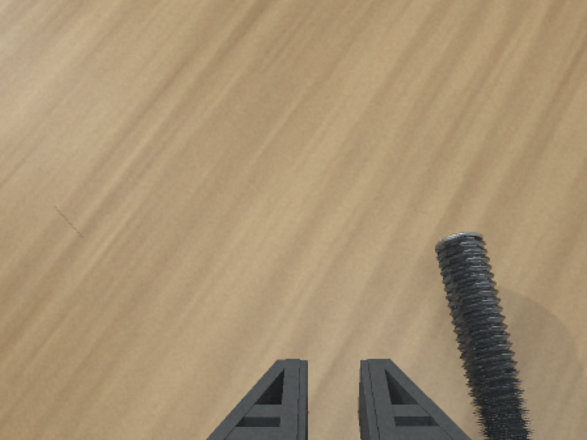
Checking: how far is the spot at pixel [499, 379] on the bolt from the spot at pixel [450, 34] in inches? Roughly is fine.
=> 4 in
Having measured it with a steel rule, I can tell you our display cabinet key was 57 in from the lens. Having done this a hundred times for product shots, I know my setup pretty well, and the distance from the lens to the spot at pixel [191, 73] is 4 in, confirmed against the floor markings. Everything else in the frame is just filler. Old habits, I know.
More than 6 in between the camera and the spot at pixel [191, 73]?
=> No
